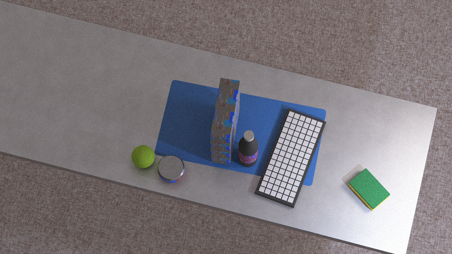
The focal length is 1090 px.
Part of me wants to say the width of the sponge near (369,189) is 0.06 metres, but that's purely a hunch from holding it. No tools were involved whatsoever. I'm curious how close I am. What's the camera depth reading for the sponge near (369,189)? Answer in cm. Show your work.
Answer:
Actual size ~ 7.9 cm
Opposite edges: (360, 197), (378, 181)
Size in the image = sqrt((378 - 360)**2 + (197 - 181)**2) = 24 px
Depth = focal length * actual size / size in the image = 1090 * 7.9 / 24 = 358.8 cm
